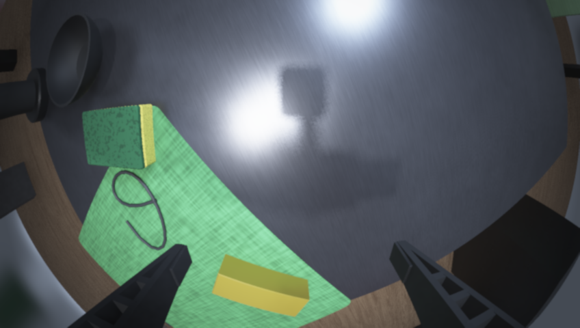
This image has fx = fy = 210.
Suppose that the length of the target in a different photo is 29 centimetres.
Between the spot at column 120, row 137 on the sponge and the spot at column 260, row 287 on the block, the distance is 20.6 centimetres.
